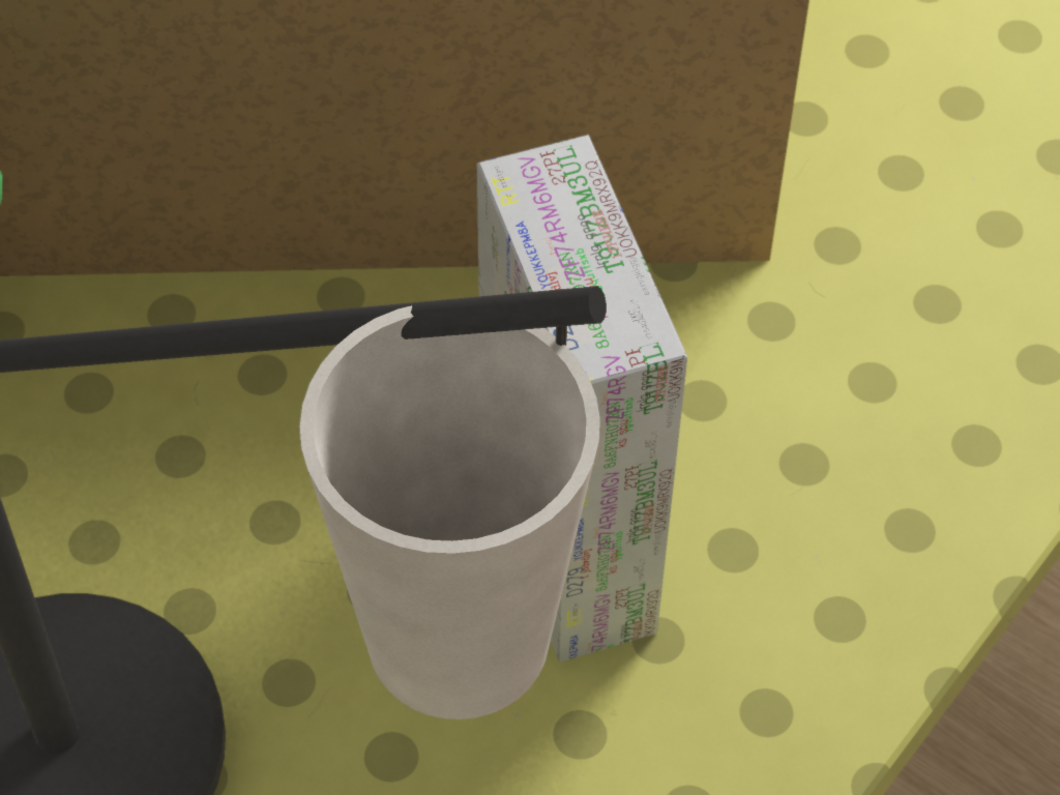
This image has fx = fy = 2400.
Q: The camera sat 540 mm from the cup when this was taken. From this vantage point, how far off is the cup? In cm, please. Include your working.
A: Depth = 54.0 cm (as stated)
So the depth is 54.0 cm.
